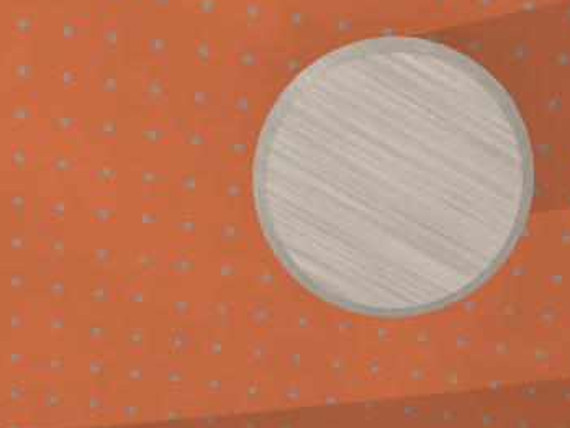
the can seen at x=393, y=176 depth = 7.5 inches
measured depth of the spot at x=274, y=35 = 11.6 inches
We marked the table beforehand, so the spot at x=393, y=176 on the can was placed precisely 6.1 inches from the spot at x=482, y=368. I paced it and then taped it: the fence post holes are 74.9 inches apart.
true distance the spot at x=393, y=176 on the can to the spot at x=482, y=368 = 6.1 inches
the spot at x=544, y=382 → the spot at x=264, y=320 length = 4.9 inches
